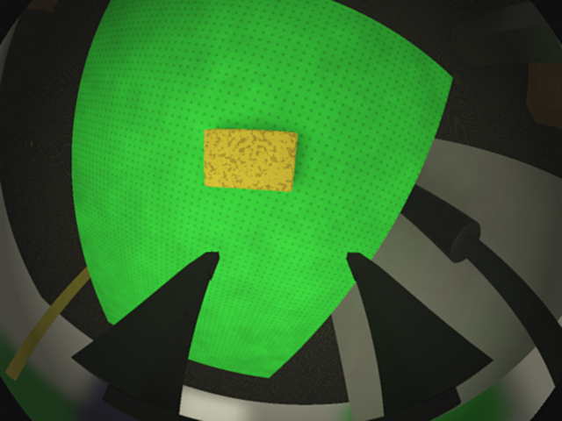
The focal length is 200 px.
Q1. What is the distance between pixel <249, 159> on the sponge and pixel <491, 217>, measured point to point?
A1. 51.8cm

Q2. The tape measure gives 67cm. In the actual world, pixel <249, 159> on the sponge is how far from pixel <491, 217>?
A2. 67cm

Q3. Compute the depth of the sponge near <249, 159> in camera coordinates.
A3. 25cm

